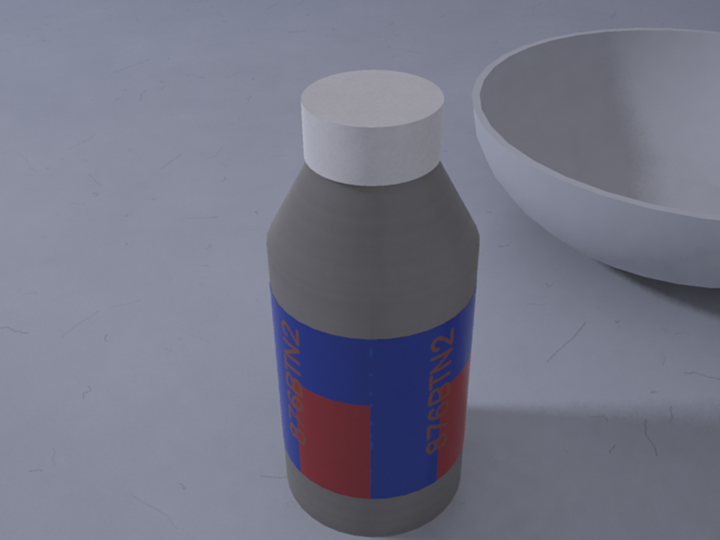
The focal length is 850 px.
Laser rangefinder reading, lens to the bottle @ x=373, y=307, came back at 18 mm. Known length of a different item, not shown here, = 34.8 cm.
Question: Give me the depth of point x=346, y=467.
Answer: 20.7 cm

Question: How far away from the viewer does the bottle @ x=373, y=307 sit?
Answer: I think there's been a mix-up: it looks like 17.8 cm, not 18 mm.

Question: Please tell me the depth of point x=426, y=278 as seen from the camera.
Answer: 17.9 cm

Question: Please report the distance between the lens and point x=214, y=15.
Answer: 57.3 cm

